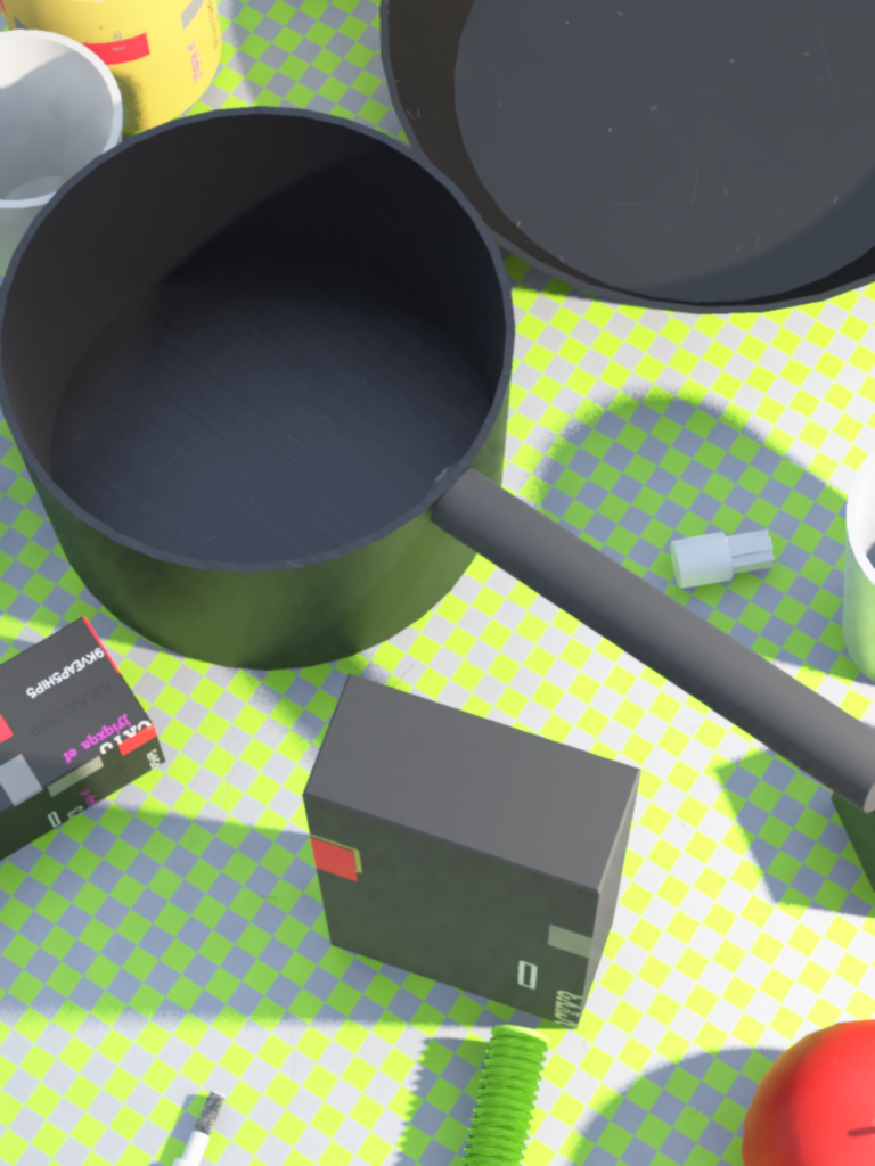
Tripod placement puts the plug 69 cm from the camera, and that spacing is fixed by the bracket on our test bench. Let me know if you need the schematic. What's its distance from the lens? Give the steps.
Distance ≈ 69.0 cm (from the question)
There's nothing to calculate: the depth is 69.0 cm.
